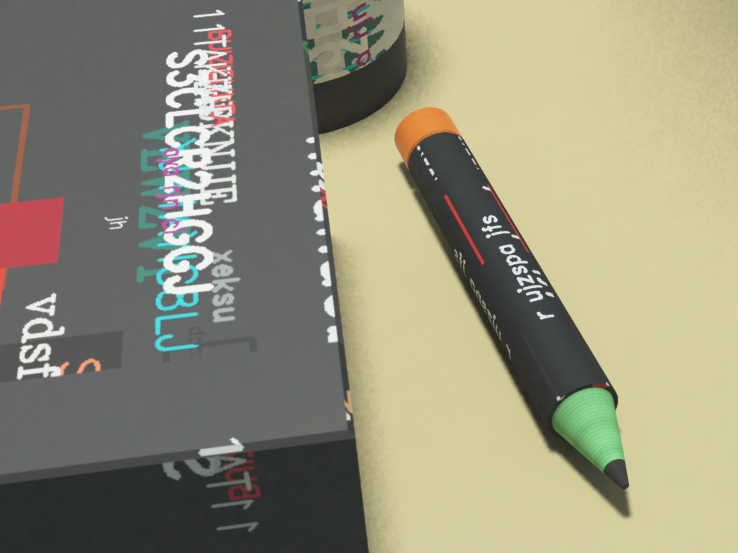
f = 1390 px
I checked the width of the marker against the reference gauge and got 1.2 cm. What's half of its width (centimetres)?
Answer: 0.6 cm
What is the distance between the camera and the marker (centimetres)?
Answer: 23.2 cm
